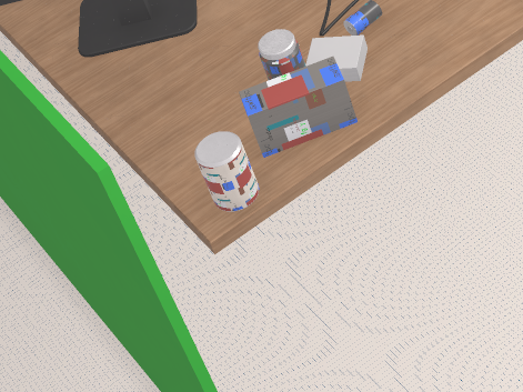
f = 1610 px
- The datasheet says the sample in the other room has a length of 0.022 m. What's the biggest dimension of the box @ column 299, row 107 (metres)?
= 0.16
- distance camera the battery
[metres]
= 2.7
